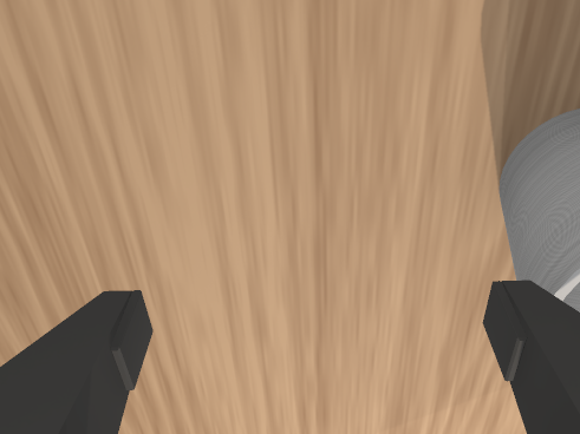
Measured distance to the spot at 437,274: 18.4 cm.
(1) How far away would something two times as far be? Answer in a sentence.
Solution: Going by the figure you gave, it's 36.8 cm.
